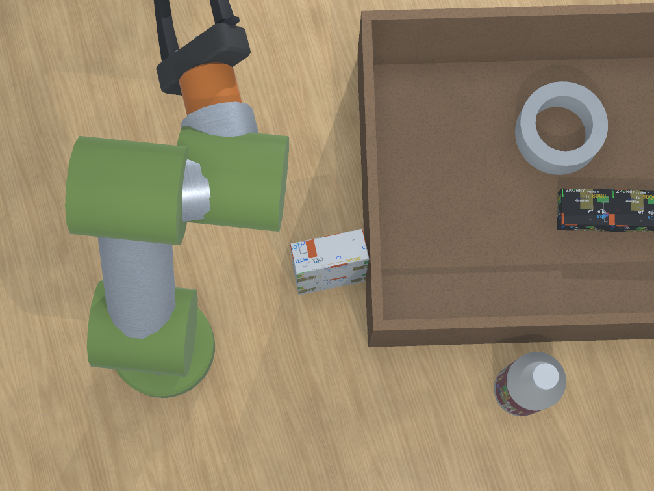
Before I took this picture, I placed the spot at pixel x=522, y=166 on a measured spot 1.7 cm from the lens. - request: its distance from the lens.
1.7 cm can't be right. It looks like about 1.7 m.

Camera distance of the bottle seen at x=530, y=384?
The bottle seen at x=530, y=384 sits about 1.5 m away.

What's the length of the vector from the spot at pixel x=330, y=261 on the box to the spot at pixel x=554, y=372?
0.3 m

